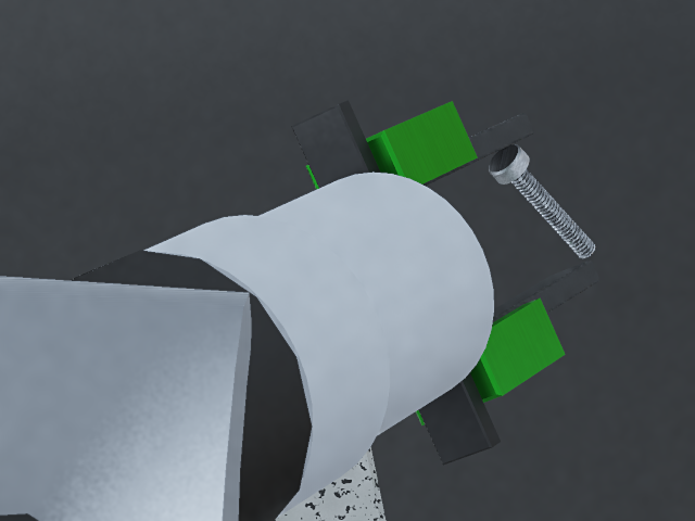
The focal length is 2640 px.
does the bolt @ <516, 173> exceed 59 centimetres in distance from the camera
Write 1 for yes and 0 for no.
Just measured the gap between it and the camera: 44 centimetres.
0
